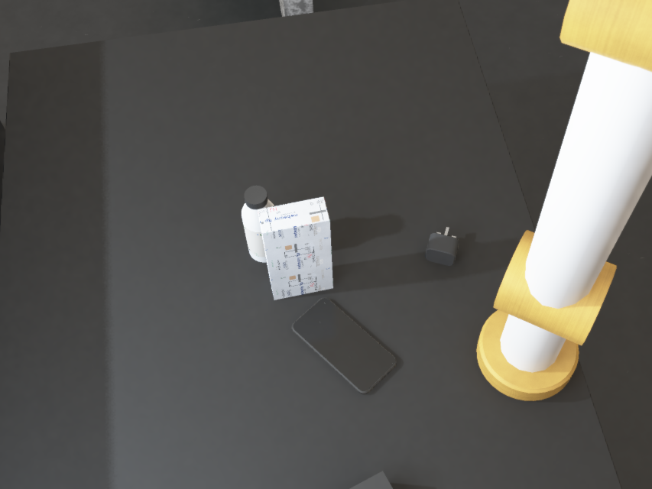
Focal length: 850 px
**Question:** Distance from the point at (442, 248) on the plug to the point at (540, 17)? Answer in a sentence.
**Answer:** The point at (442, 248) on the plug and the point at (540, 17) are 1588 millimeters apart.

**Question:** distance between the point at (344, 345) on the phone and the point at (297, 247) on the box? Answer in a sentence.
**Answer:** Measured in 3D, the distance from the point at (344, 345) on the phone to the point at (297, 247) on the box is 157 millimeters.

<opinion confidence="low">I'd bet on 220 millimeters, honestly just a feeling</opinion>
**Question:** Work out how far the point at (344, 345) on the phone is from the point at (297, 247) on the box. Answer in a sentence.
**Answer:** A string stretched from the point at (344, 345) on the phone to the point at (297, 247) on the box would measure 157 millimeters.

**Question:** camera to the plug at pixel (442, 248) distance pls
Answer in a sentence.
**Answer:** Seen from the camera, the plug at pixel (442, 248) lies at a depth of 1173 millimeters.

